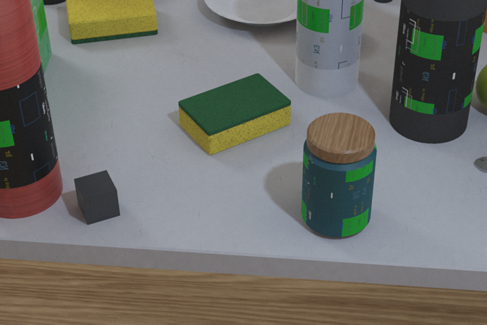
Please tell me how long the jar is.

About 4.8in.

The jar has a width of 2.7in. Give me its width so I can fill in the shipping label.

2.7in.

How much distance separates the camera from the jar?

About 34.3in.

